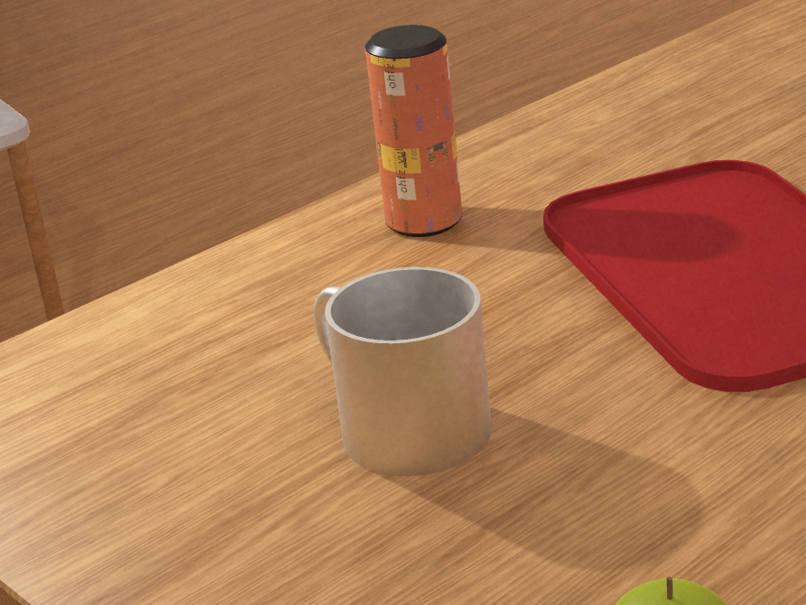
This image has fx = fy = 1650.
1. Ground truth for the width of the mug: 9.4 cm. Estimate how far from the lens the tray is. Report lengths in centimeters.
About 121.4 cm
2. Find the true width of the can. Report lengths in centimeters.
About 6.1 cm
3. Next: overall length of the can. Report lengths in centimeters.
About 16.4 cm
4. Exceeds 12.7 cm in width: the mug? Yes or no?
No
